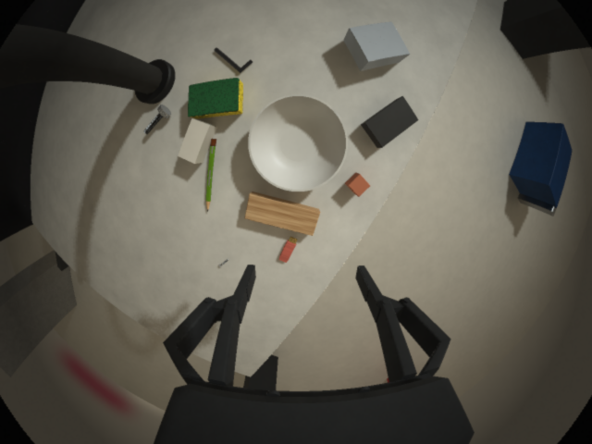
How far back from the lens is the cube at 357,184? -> 327 millimetres
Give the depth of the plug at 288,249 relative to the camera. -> 384 millimetres
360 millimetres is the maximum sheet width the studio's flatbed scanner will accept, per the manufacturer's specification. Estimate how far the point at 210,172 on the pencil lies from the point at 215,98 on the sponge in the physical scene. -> 125 millimetres
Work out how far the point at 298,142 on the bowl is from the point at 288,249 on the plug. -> 187 millimetres
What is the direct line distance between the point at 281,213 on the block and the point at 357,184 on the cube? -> 131 millimetres
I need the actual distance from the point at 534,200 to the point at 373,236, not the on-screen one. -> 1328 millimetres
